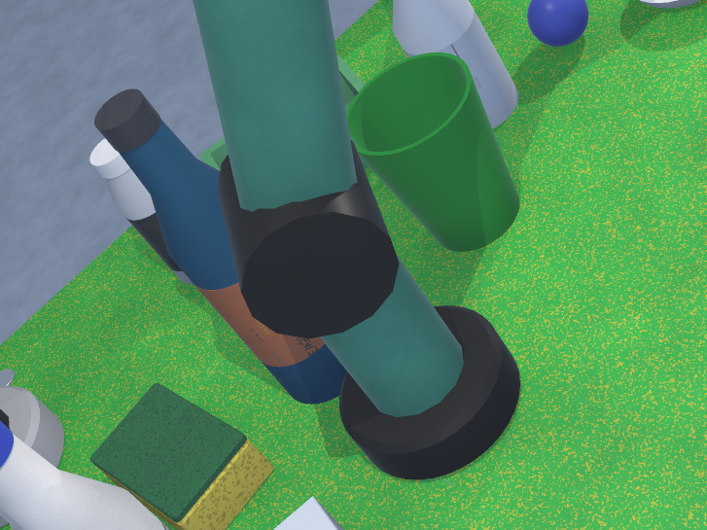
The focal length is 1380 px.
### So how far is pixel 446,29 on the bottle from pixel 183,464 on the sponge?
32.1 cm

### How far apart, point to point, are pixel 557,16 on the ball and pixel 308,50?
37.3 cm

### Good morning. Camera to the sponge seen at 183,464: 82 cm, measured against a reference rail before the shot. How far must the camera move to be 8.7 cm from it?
73.3 cm

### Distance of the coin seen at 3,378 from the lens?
102.7 cm

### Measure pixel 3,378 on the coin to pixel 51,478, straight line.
41.4 cm

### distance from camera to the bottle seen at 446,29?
89 cm

